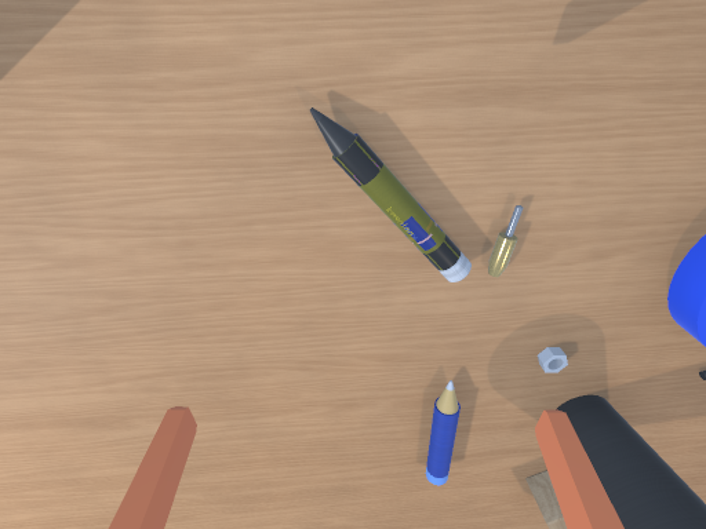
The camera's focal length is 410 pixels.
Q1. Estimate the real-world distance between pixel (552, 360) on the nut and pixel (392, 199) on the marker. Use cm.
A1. 16.9cm

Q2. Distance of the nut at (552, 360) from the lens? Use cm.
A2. 27.5cm

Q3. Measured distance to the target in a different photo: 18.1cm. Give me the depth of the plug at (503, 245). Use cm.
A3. 22.3cm

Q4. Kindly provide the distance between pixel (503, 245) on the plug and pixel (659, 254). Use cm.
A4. 10.6cm

